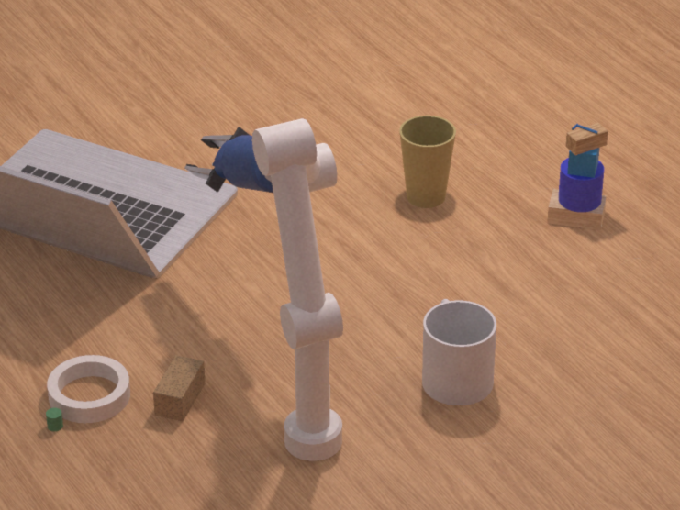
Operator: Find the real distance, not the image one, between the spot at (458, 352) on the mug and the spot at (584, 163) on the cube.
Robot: roughly 0.42 m
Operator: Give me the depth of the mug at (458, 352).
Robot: roughly 2.55 m
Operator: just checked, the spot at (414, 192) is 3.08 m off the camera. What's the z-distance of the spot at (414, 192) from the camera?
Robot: 3.08 m
